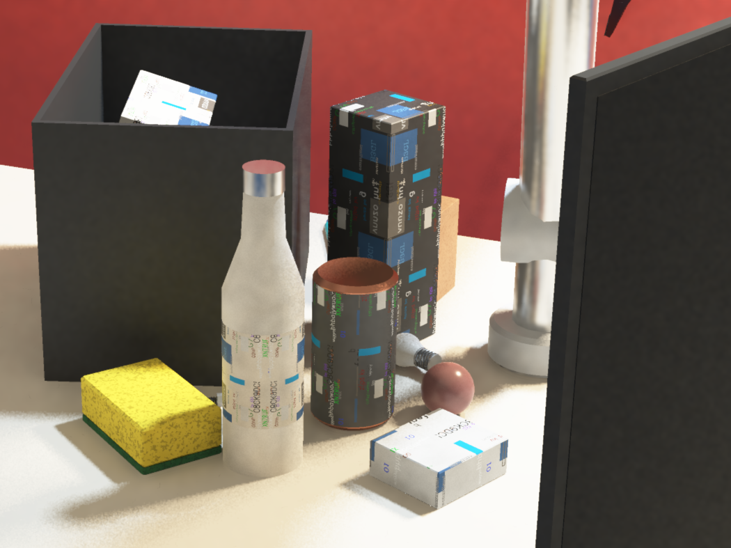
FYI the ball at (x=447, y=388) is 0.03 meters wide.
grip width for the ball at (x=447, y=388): 0.03 meters
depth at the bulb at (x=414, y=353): 1.04 meters
